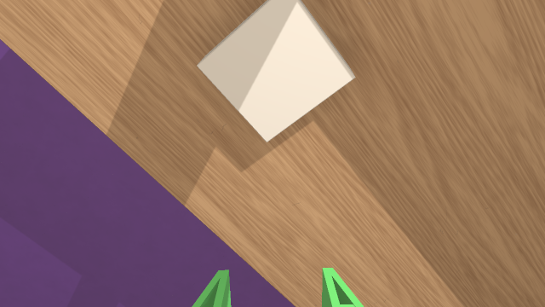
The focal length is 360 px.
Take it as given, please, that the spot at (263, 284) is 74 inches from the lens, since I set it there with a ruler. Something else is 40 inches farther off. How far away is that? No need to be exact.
114 inches
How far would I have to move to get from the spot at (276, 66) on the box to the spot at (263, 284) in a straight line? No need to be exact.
66 inches
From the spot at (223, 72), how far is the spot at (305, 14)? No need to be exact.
4 inches
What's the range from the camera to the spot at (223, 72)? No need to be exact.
16 inches
